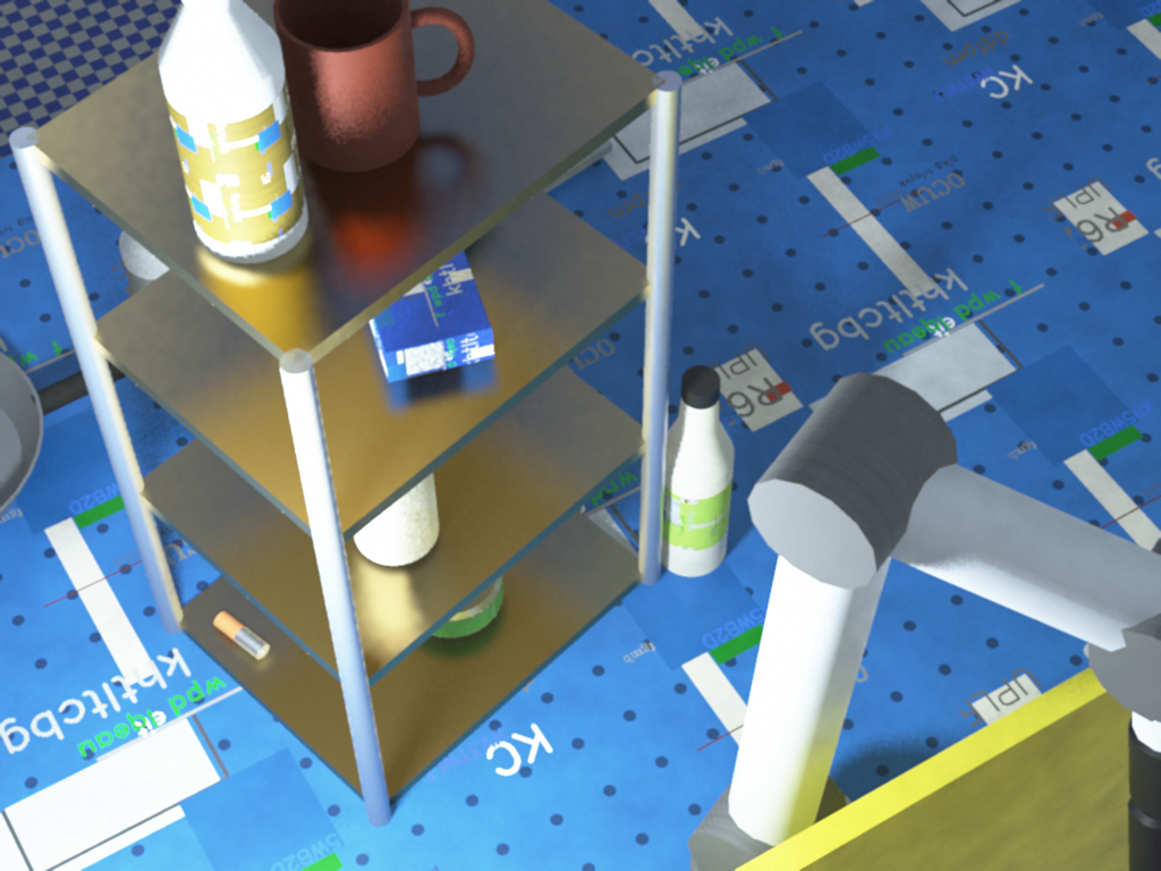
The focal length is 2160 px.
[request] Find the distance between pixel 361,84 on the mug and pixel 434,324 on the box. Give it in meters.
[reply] It's about 0.23 m.
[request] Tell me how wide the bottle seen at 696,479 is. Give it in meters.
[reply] About 0.05 m across.
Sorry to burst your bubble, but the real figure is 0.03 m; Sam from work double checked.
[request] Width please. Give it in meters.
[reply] 0.03 m wide.
